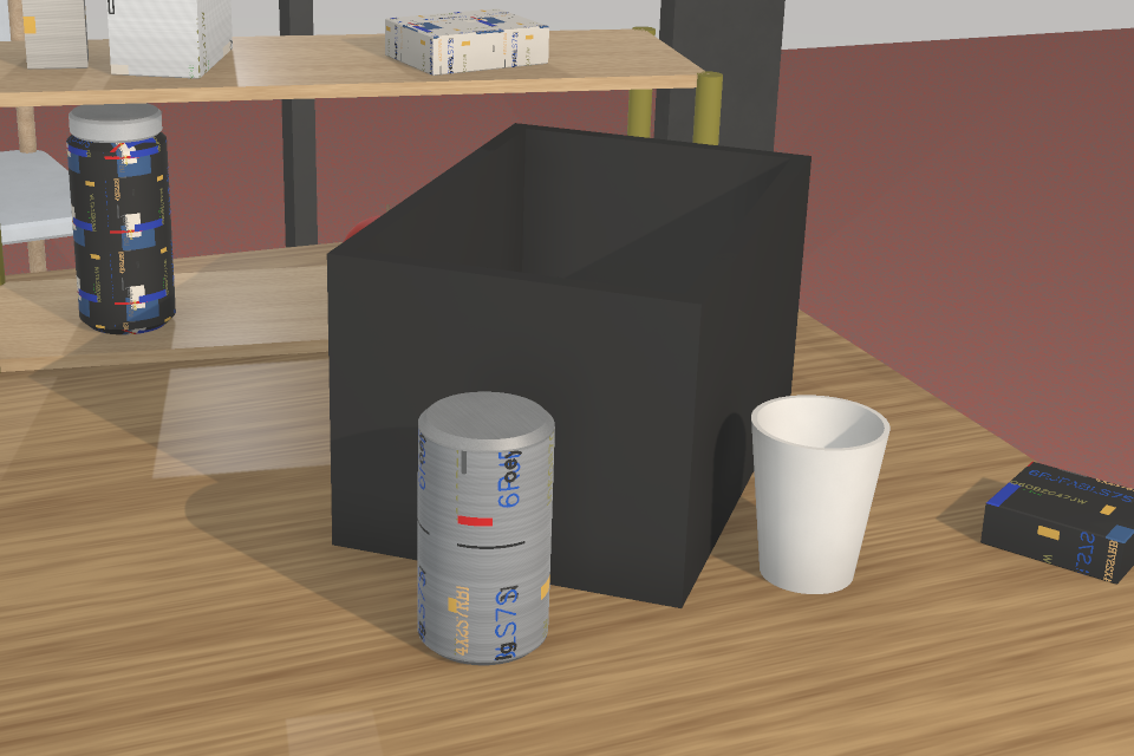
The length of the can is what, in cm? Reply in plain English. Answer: Roughly 13.3 cm.
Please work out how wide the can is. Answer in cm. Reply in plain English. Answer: Close to 6.4 cm.
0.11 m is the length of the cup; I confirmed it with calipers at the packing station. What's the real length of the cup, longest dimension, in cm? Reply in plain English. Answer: 11 cm.
